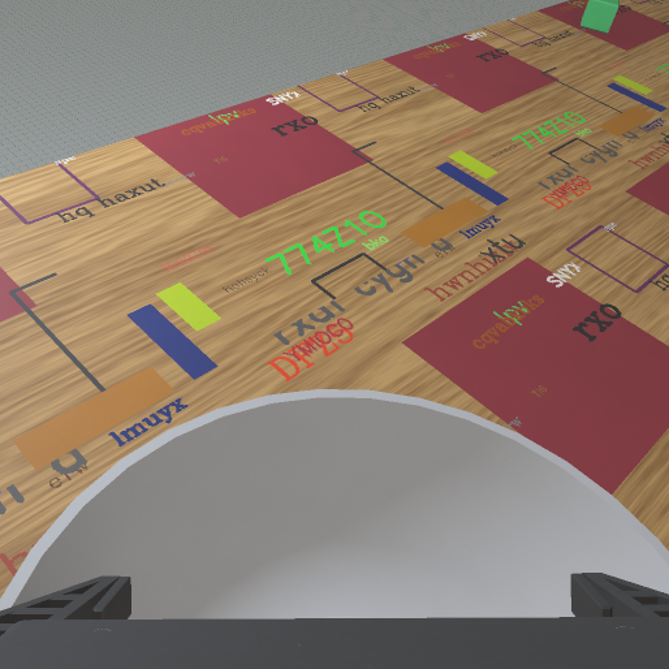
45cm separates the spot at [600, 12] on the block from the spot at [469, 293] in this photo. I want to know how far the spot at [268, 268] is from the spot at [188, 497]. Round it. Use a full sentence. The distance from the spot at [268, 268] to the spot at [188, 497] is 16cm.
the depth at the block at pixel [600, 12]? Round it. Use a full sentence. Measured from the camera, the block at pixel [600, 12] is 68cm away.
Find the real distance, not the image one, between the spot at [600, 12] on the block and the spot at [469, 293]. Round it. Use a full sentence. Going straight from the spot at [600, 12] on the block to the spot at [469, 293] covers 45cm.
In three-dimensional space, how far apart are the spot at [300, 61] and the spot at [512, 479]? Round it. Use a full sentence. As the crow flies, the spot at [300, 61] to the spot at [512, 479] is 247cm.
